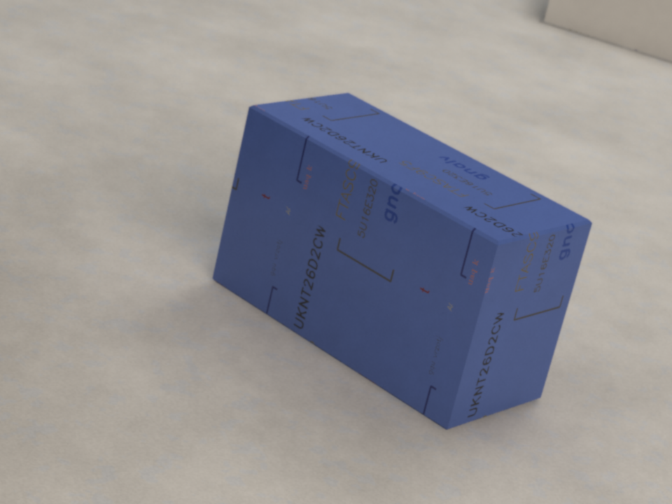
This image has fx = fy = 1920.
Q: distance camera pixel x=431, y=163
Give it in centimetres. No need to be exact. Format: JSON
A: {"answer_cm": 52}
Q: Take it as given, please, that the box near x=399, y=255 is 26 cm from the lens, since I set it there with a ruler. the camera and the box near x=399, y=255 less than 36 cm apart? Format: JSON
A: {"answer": true}
